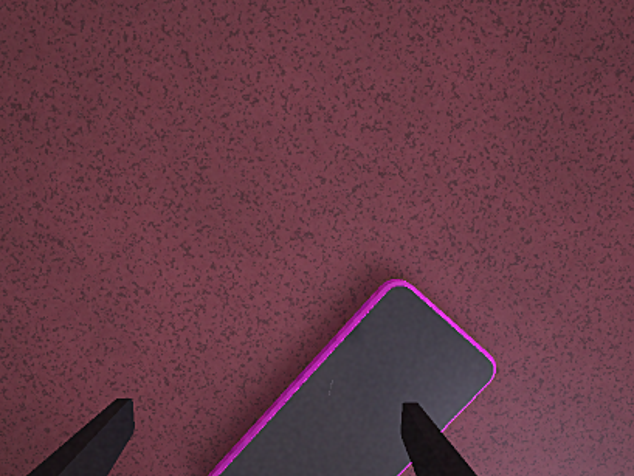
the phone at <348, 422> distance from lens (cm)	17.2
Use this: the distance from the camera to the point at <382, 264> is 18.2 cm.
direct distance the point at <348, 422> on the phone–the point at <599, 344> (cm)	14
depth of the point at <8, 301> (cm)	16.5
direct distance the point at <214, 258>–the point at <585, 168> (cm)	19.1
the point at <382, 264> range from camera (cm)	18.2
